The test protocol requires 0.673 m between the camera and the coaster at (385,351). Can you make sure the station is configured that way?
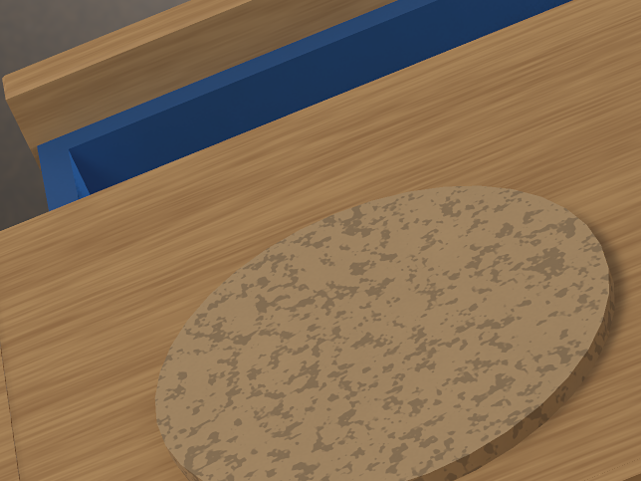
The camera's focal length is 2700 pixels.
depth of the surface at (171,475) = 0.523 m
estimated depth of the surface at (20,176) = 1.023 m
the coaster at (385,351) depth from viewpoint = 0.525 m
